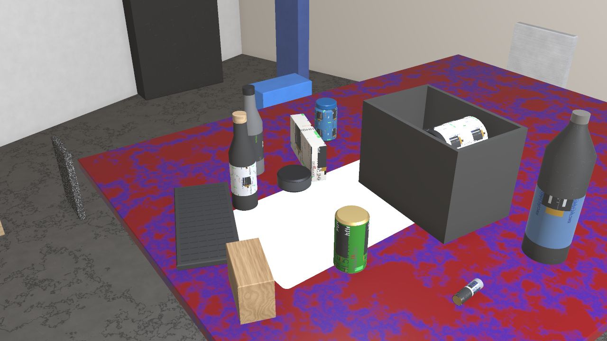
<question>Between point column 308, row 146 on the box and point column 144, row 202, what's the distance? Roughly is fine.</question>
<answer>42 centimetres</answer>
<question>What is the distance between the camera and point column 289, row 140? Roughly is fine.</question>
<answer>157 centimetres</answer>
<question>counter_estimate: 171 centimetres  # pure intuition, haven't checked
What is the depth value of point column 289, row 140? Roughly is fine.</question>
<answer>157 centimetres</answer>
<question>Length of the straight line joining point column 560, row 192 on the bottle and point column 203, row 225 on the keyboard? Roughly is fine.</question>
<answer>72 centimetres</answer>
